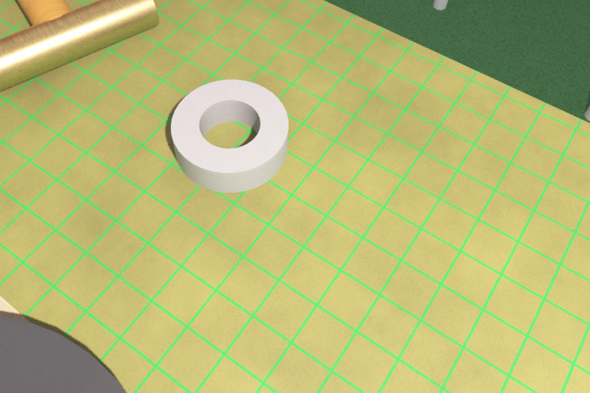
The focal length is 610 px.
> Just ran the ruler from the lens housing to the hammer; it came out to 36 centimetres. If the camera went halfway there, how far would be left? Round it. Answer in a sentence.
It works out to 18 centimetres.
